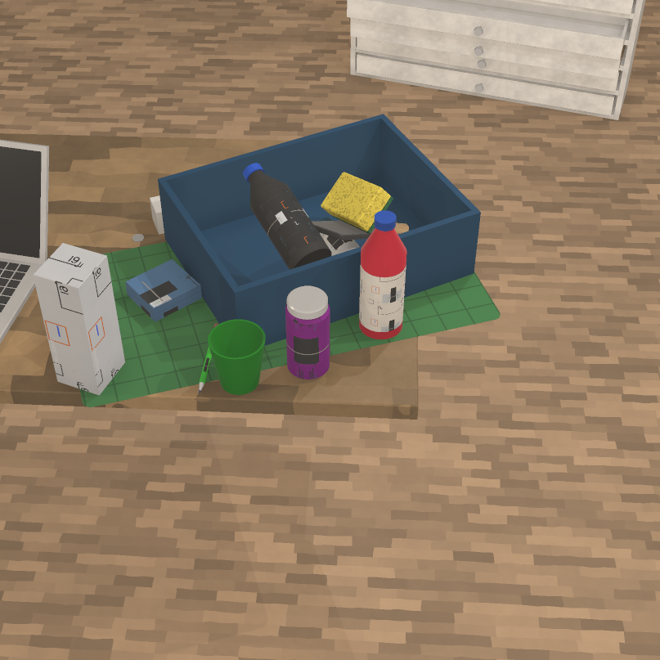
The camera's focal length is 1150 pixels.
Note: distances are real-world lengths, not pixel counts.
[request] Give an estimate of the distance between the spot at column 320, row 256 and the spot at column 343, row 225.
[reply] About 0.13 m
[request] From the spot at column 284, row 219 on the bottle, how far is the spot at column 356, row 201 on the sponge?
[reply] About 0.15 m
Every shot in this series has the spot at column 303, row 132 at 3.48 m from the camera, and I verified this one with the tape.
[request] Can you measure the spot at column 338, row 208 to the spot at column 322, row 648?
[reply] About 0.9 m
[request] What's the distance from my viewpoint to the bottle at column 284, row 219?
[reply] About 1.66 m
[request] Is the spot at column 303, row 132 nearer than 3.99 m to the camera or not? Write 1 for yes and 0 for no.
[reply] 1
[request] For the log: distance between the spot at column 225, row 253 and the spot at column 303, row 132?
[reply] About 1.72 m
